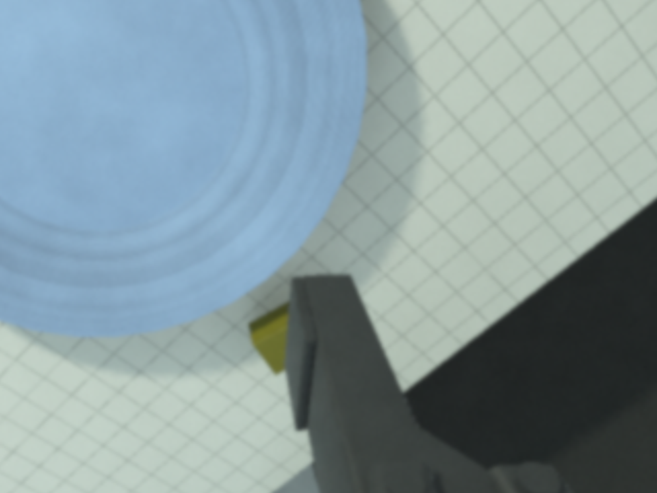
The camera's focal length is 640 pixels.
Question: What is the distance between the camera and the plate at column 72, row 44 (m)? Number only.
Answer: 0.265

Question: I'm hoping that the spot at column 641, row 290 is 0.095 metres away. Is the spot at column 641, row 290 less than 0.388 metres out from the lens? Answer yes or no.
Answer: No.

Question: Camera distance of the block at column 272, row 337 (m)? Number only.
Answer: 0.338

